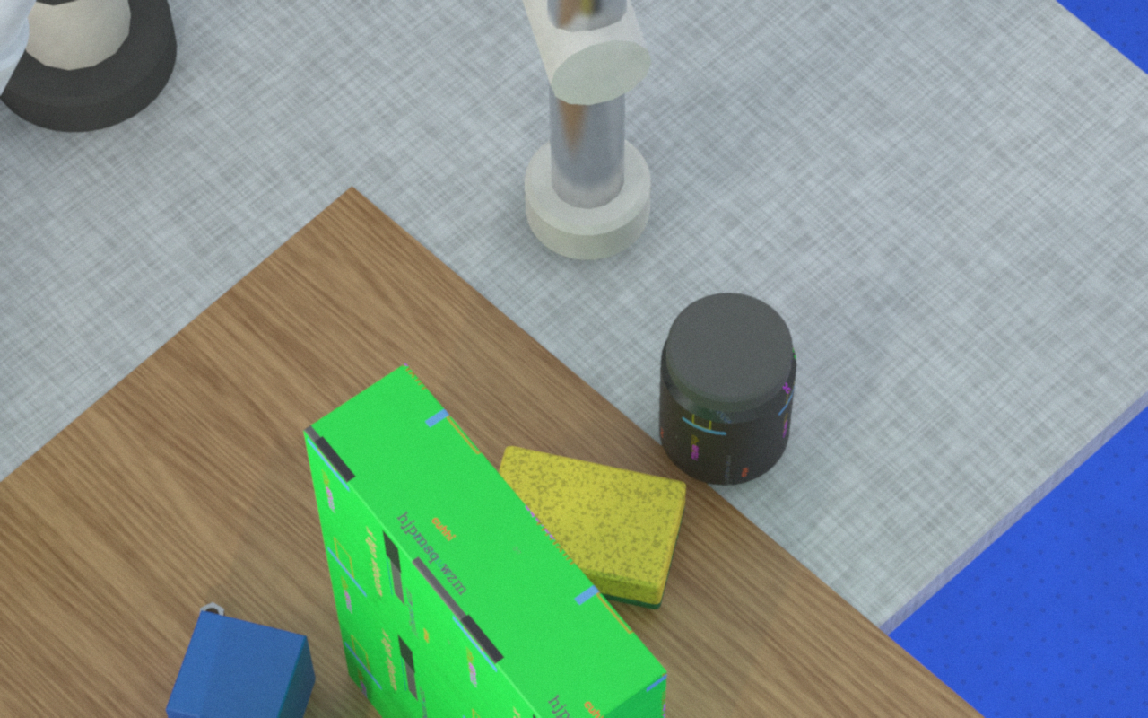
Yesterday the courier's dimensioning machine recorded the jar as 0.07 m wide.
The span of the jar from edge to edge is 0.07 m.
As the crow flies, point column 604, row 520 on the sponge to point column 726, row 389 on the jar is 0.1 m.
